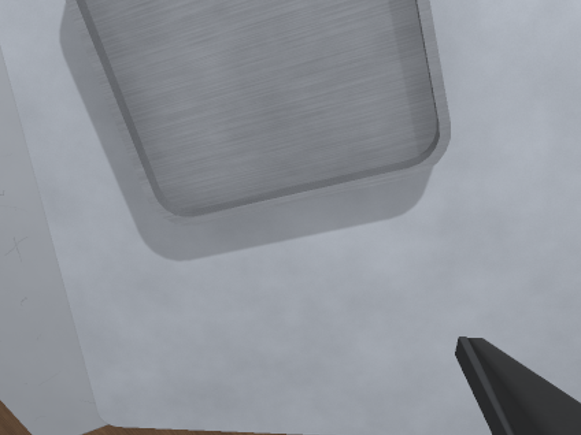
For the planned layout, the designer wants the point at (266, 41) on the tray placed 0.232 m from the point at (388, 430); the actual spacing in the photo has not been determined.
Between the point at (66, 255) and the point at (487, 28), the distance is 0.322 m.
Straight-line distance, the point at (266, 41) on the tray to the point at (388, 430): 0.319 m.
